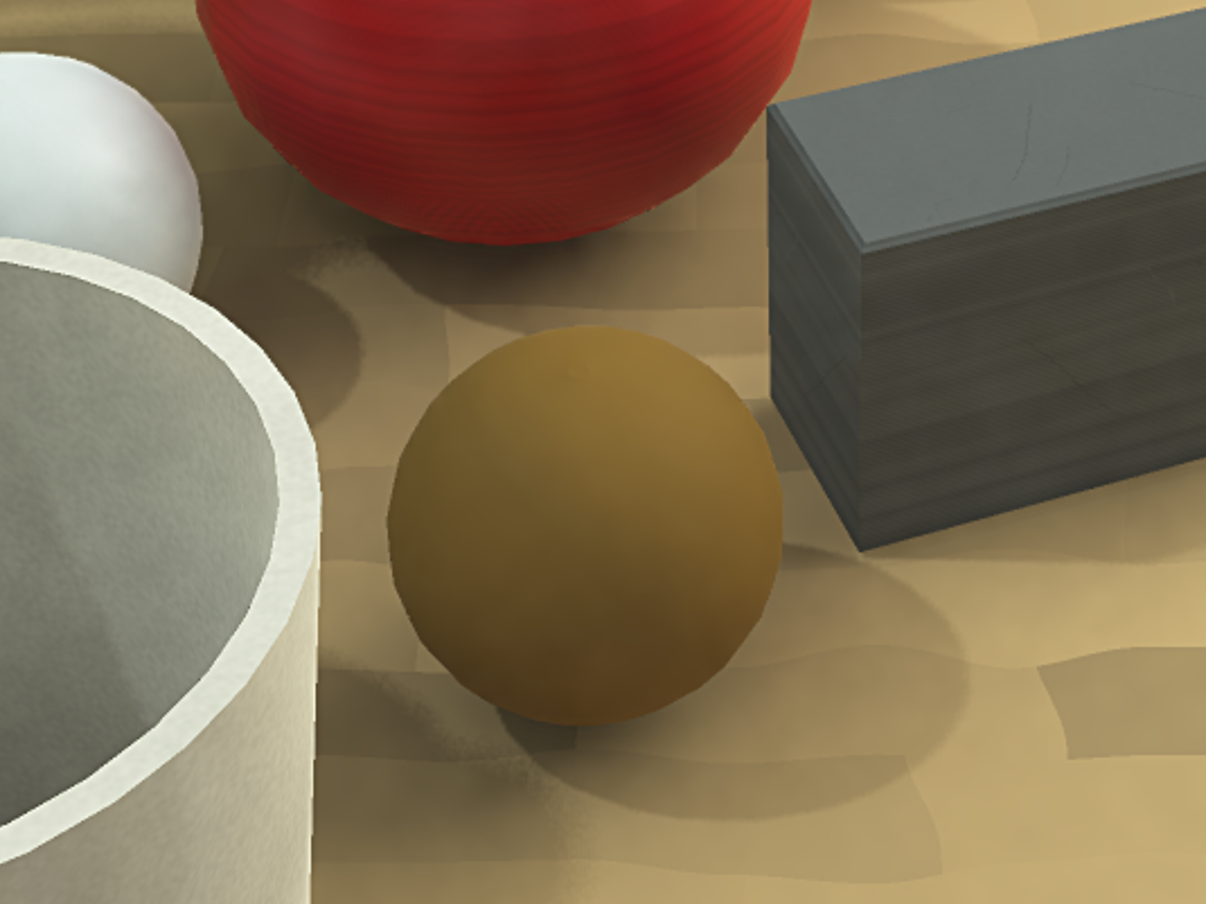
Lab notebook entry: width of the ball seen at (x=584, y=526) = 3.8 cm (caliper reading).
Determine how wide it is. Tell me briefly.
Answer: 3.8 cm wide.
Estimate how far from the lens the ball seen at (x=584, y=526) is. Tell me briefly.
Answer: 31.5 cm.
